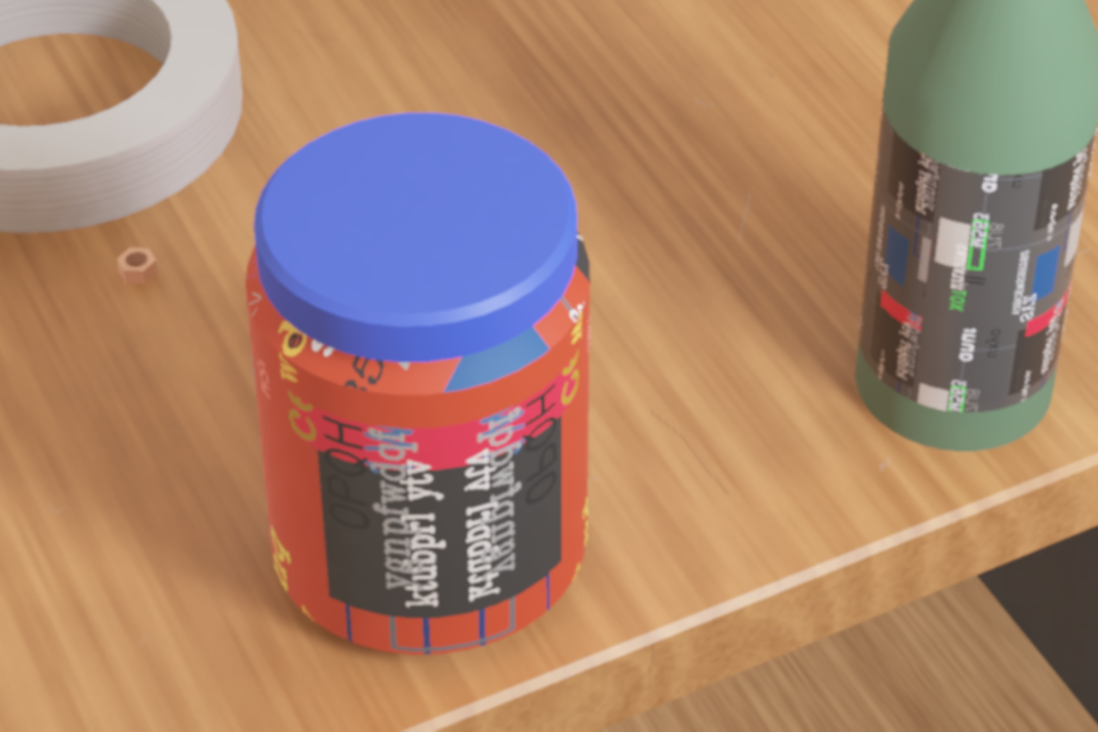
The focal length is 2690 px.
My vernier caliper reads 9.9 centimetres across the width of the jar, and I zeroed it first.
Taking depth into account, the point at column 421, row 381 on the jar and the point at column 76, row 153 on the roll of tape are 26.9 centimetres apart.
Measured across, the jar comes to 9.9 centimetres.
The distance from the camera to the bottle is 83.8 centimetres.
